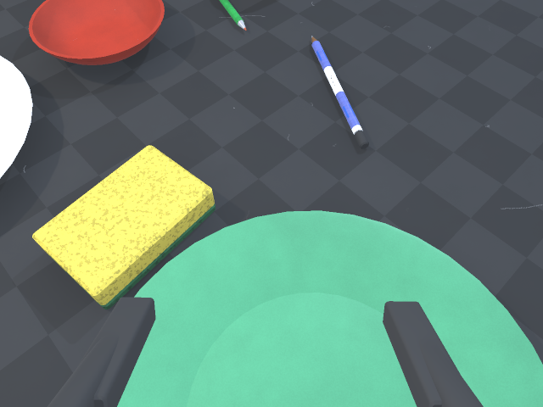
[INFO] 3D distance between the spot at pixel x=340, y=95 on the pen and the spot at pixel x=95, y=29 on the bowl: 245 mm
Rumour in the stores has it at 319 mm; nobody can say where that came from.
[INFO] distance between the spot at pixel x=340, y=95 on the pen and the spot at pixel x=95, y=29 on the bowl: 245 mm
